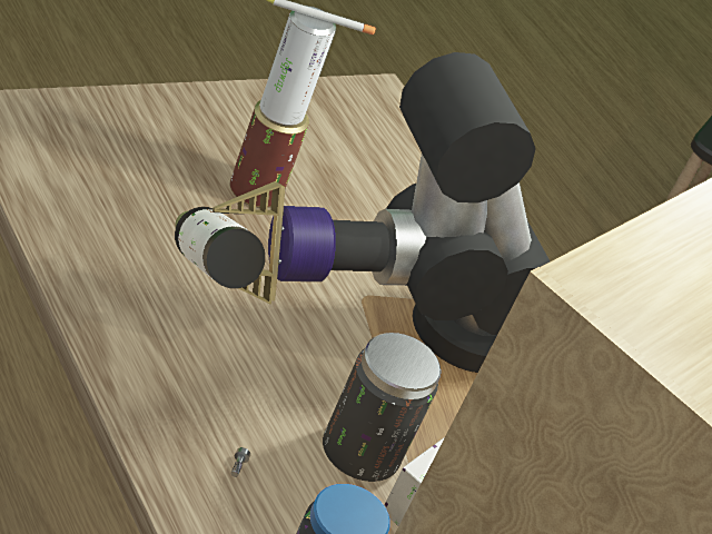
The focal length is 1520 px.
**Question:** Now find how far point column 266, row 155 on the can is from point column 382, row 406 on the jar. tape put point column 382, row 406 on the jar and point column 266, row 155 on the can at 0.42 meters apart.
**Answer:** 0.42 meters.

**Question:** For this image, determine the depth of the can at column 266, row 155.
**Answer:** 1.77 meters.

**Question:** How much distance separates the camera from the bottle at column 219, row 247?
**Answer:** 1.45 meters.

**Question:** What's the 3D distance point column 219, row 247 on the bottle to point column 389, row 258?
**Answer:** 0.22 meters.

